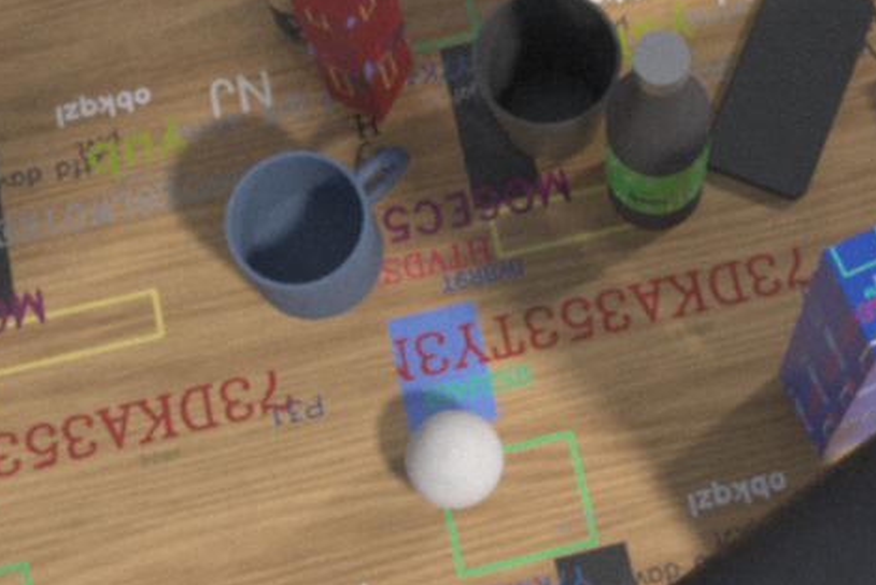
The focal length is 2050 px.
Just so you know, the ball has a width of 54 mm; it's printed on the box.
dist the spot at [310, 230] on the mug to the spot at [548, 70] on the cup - 177 mm.
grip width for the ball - 54 mm.
